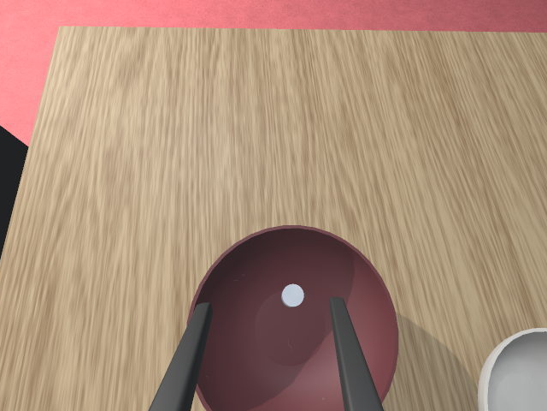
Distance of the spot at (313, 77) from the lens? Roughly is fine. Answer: 0.41 m.
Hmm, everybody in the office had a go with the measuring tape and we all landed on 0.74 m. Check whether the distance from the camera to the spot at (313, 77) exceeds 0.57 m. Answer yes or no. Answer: Yes.
